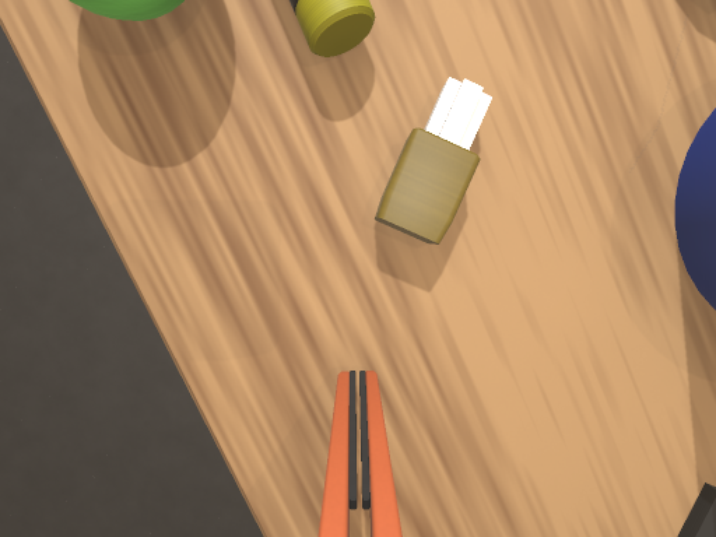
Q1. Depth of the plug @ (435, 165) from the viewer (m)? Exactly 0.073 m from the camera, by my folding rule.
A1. 0.073 metres.

